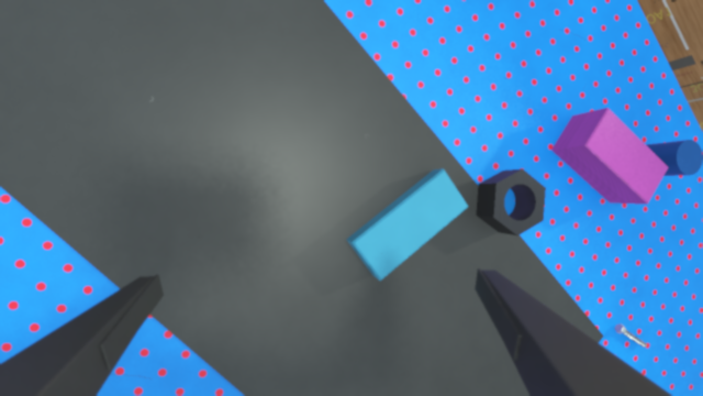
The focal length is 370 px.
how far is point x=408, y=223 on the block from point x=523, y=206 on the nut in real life about 9.1 cm
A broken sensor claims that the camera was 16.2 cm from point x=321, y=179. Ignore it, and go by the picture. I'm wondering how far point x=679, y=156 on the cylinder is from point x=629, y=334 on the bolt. about 14.1 cm
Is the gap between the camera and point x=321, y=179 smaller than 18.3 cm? no
